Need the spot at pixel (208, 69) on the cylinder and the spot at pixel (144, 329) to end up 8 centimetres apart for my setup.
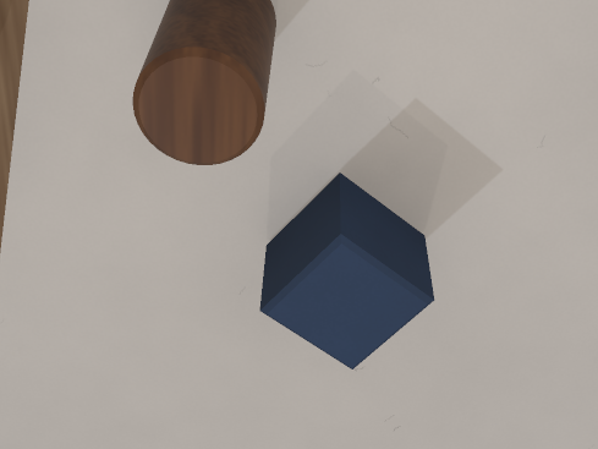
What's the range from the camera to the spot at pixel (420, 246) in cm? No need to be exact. 24 centimetres, roughly.
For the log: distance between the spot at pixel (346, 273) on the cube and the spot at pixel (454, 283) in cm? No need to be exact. roughly 5 centimetres
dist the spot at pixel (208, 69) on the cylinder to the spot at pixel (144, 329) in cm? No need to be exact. Around 12 centimetres.
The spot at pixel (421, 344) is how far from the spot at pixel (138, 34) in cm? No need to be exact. roughly 12 centimetres
